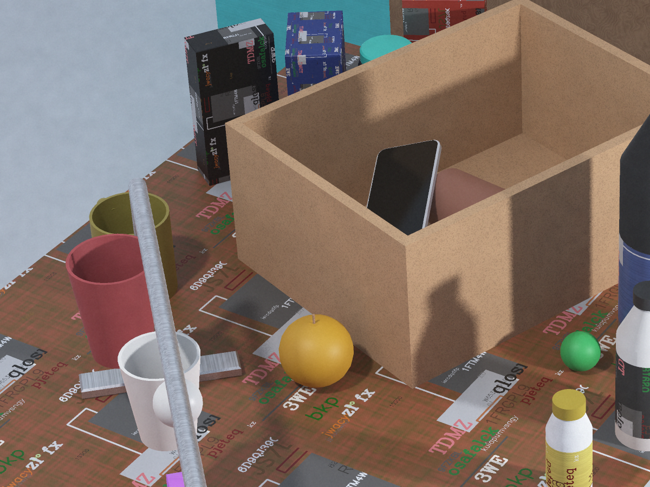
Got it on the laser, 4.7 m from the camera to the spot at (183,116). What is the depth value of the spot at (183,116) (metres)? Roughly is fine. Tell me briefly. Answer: 4.7 m from the camera.
